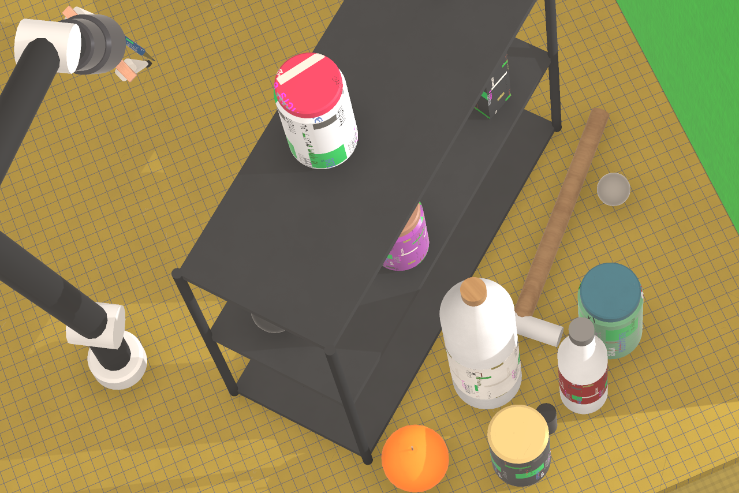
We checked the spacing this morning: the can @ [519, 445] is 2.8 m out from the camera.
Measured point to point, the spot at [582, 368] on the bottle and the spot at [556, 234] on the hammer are 0.3 m apart.
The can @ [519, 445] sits 2.8 m from the camera.
